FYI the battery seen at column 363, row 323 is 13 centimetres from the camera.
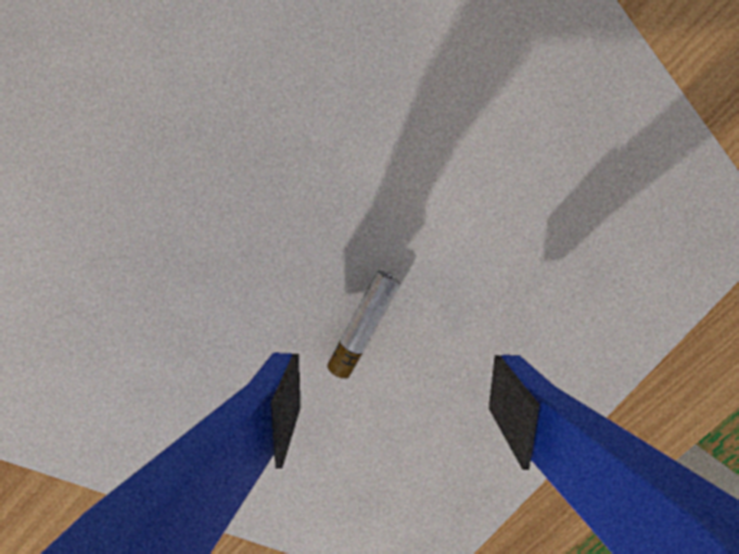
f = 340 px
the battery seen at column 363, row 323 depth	13 centimetres.
